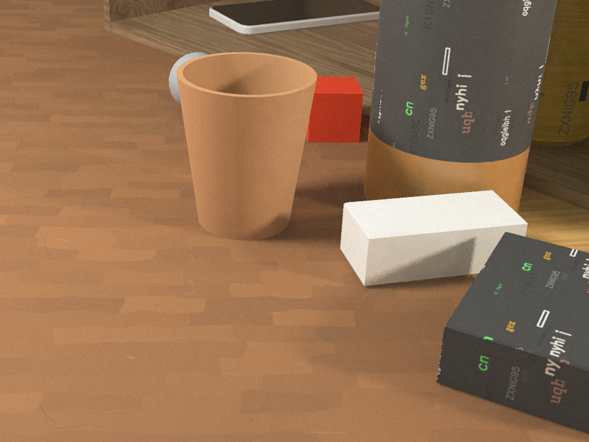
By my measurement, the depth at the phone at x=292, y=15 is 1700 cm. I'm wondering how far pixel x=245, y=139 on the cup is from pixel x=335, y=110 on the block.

15.5 cm

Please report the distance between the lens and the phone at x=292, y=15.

1700 cm can't be right. It looks like about 77.6 cm.

